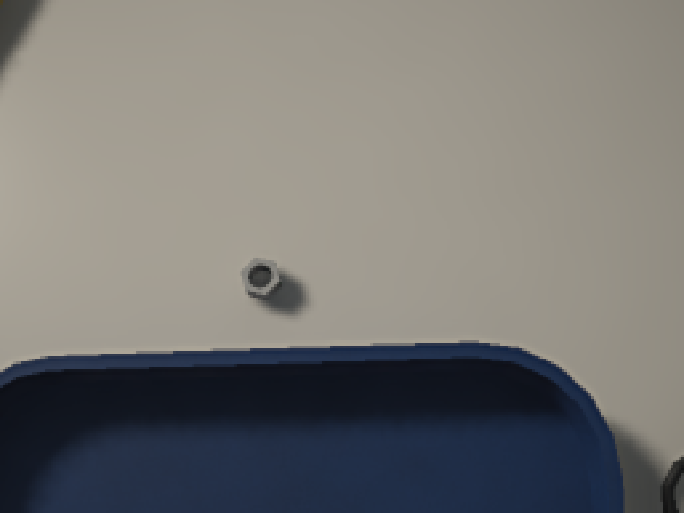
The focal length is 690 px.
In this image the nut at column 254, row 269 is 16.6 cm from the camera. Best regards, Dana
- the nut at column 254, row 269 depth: 16.6 cm
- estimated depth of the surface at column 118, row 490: 14.8 cm
